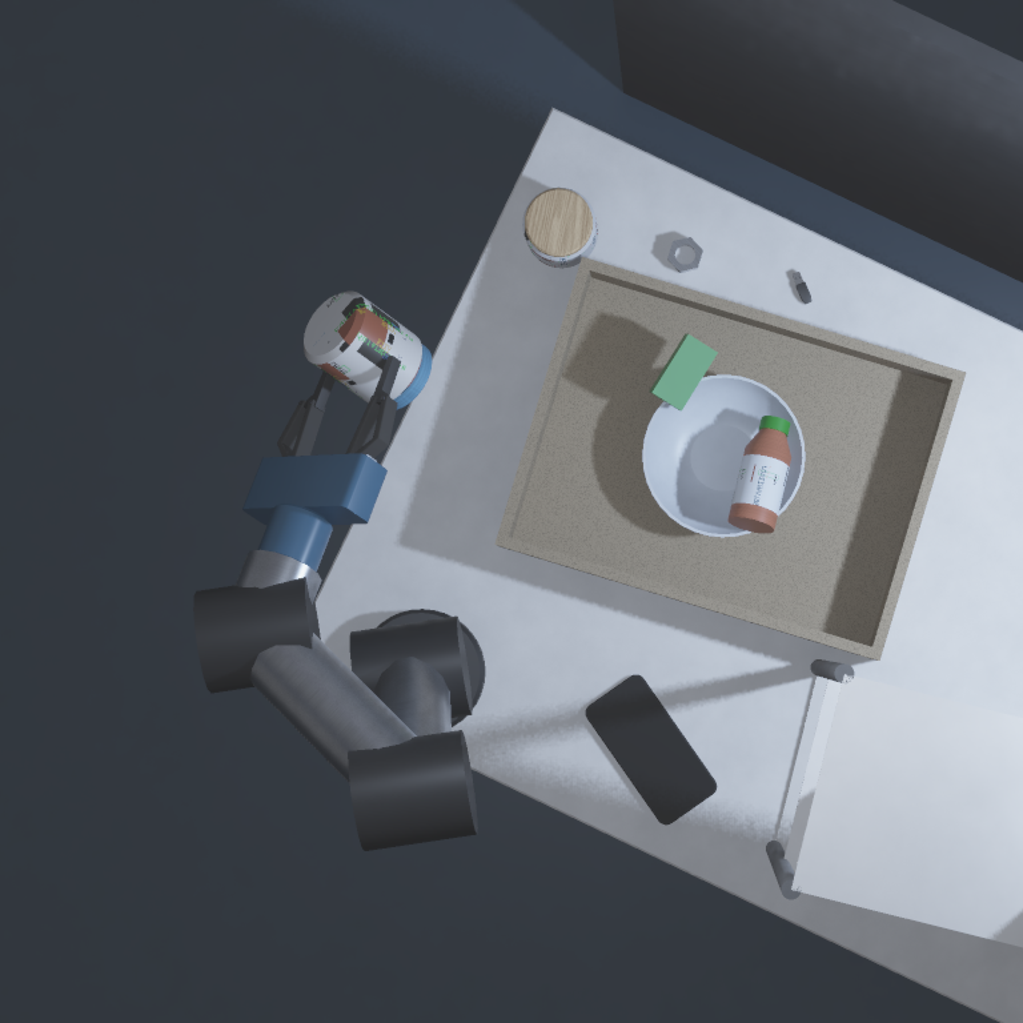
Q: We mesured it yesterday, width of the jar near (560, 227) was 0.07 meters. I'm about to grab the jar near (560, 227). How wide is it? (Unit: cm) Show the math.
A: Real span ≈ 7.0 cm, as given
Answer: 7.0 cm
